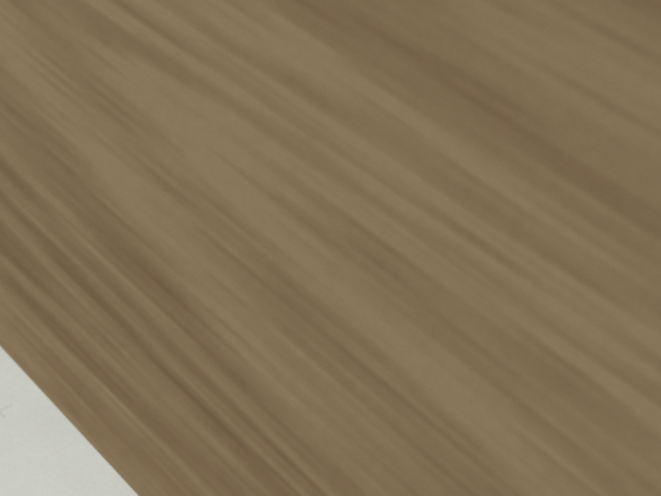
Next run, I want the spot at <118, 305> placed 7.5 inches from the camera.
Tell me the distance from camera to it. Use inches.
13.3 inches from the camera.
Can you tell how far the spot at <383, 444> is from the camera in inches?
I'd estimate 10.7 inches.
